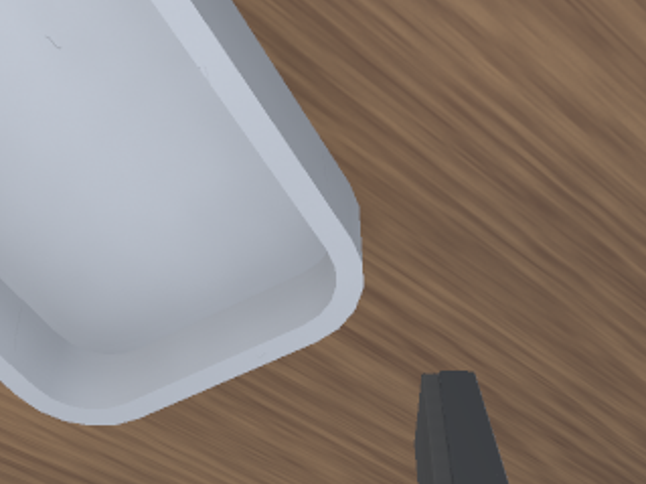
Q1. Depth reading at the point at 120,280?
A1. 22.9 cm

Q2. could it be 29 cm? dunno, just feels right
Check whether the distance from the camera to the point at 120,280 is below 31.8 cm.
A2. yep

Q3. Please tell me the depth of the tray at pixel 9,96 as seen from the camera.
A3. 19.8 cm

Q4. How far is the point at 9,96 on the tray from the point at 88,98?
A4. 1.8 cm

